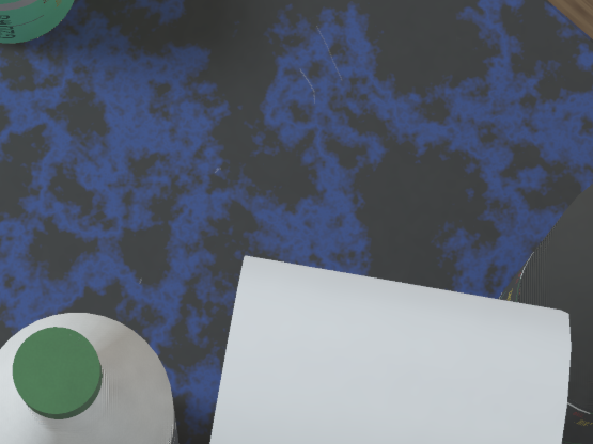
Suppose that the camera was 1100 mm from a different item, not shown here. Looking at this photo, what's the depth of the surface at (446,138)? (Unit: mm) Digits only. 1105
